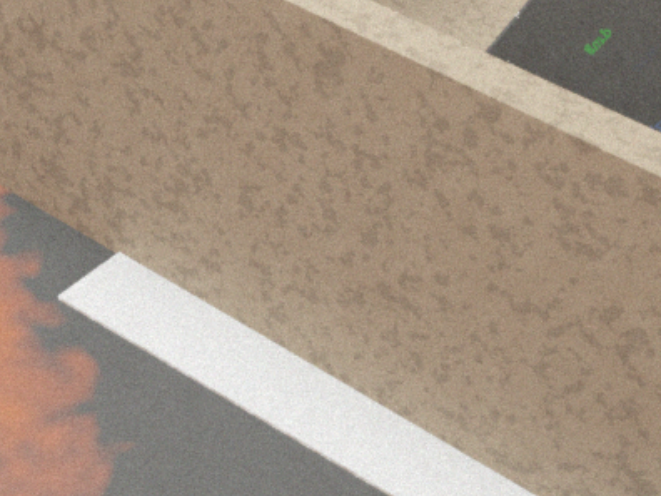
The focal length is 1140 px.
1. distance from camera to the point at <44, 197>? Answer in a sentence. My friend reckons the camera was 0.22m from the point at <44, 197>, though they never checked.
I'd estimate 0.253m.
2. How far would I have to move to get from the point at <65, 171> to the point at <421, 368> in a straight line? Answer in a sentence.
It comes to 0.088m.
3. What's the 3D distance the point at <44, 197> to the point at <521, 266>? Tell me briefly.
Approximately 0.115m.
